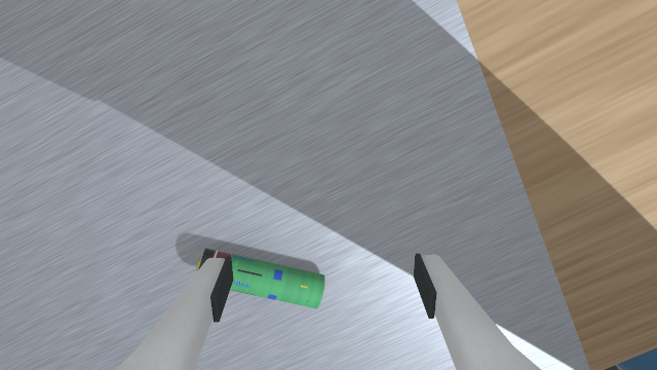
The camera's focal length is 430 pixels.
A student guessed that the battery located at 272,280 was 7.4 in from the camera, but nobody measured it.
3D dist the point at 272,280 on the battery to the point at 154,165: 3.2 in.
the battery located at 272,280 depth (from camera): 8.6 in.
